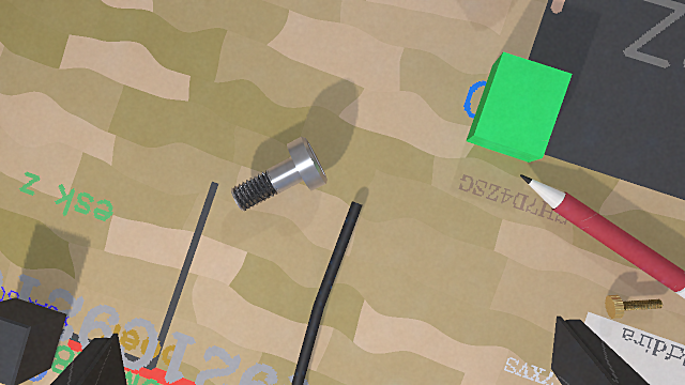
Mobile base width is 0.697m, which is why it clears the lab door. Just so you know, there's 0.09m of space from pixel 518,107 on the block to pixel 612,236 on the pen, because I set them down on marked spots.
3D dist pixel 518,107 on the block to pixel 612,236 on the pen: 0.09m
